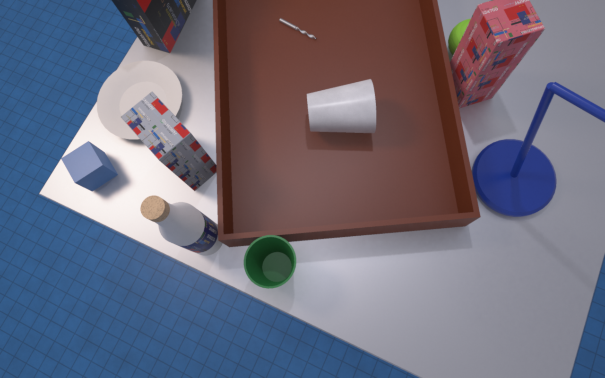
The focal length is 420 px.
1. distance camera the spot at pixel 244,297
149.6cm
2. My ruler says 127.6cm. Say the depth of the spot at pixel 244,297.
127.6cm
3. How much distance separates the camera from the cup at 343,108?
58.8cm
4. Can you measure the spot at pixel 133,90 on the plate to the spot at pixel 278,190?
29.8cm
